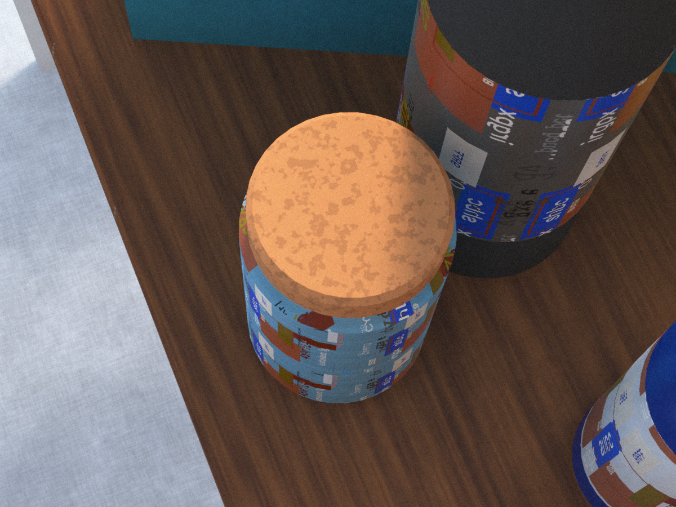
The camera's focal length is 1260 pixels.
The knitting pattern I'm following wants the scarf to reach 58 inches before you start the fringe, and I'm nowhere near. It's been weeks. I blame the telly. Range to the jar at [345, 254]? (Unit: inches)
14.3 inches

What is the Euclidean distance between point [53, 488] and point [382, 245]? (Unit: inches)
42 inches

